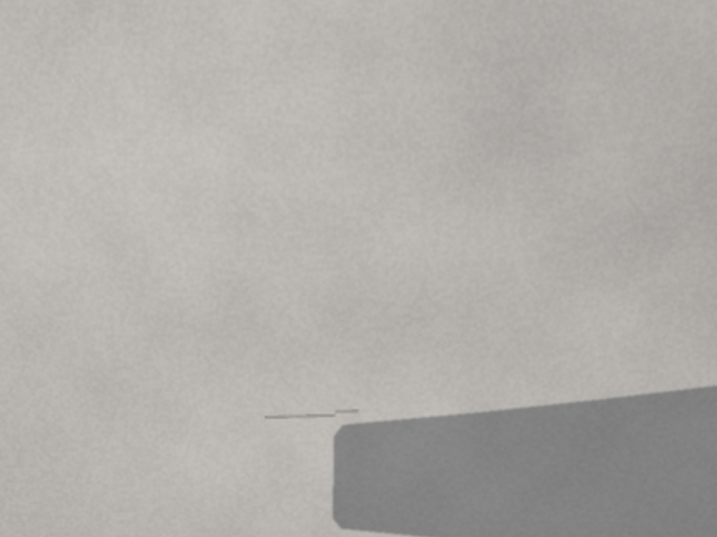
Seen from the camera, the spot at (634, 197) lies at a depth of 171 millimeters.
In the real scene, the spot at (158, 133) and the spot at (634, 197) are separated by 69 millimeters, point to point.
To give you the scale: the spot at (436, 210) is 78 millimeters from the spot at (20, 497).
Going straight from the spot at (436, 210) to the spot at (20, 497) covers 78 millimeters.
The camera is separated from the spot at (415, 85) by 164 millimeters.
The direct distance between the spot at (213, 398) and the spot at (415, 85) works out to 55 millimeters.
